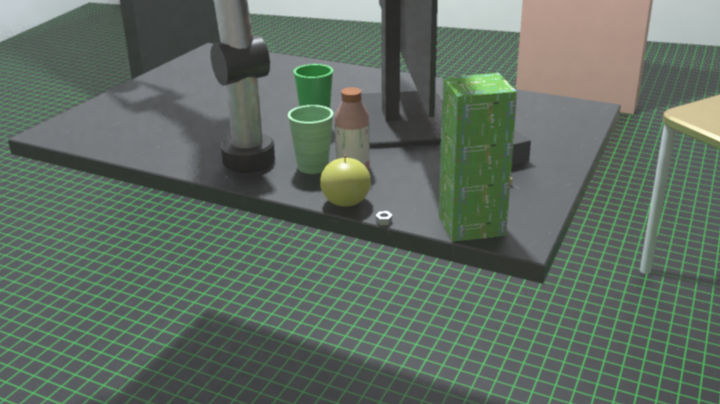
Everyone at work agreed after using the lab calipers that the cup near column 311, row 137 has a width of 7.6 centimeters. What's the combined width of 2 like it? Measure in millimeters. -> That comes to 152 mm.
